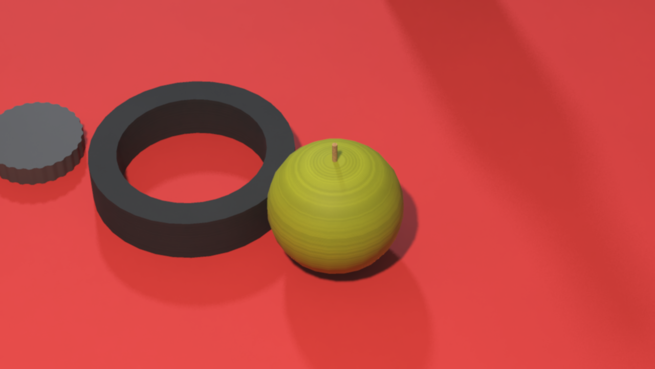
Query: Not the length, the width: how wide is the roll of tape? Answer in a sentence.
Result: The width of the roll of tape is 0.094 meters.
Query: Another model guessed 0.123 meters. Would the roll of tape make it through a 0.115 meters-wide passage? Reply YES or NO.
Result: YES
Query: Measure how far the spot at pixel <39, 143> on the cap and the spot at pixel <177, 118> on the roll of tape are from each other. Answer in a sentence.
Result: The direct distance between the spot at pixel <39, 143> on the cap and the spot at pixel <177, 118> on the roll of tape works out to 0.073 meters.
